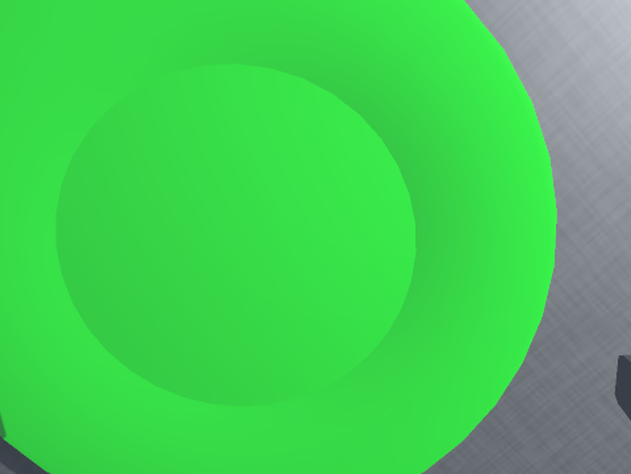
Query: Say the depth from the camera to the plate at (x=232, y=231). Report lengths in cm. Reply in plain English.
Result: Looks like 22.8 cm.
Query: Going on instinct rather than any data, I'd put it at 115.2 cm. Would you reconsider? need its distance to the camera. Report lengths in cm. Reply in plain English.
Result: It's roughly 22.8 cm from the lens.
